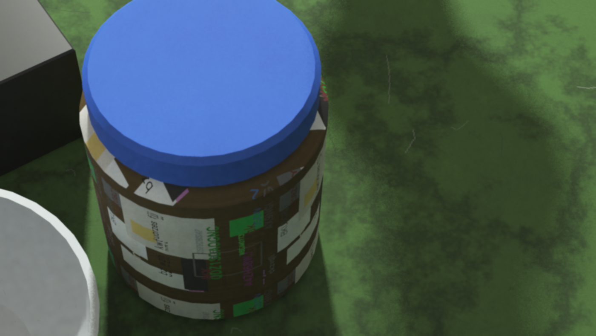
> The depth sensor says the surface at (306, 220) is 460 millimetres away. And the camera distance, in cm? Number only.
46
